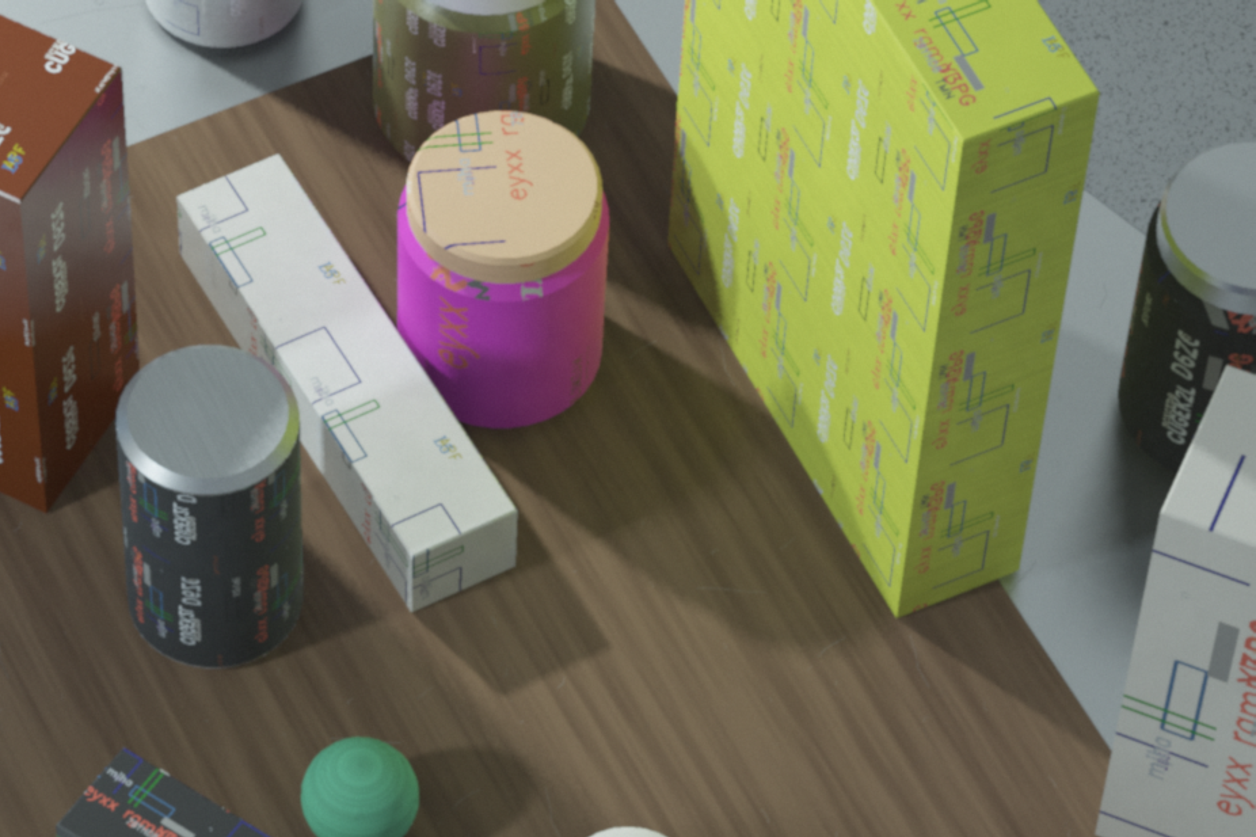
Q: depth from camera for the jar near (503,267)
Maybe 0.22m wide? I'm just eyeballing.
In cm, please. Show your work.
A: Physical size ≈ 7.8 cm
Endpoints: (397, 266), (605, 272)
Size in pixels = √((605 - 397)² + (272 - 266)²) = 208 px
Focal length ≈ 5590 px
Depth = focal length · physical size / size in pixels = 5590 · 7.8 / 208 = 209.6 cm
